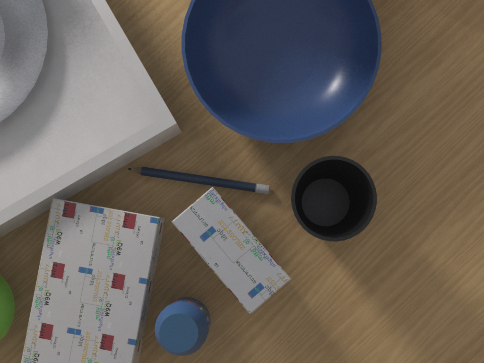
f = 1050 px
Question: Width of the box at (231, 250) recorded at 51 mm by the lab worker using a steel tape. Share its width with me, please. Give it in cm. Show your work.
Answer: Physical size = 5.1 cm, as given
So the width is 5.1 cm.
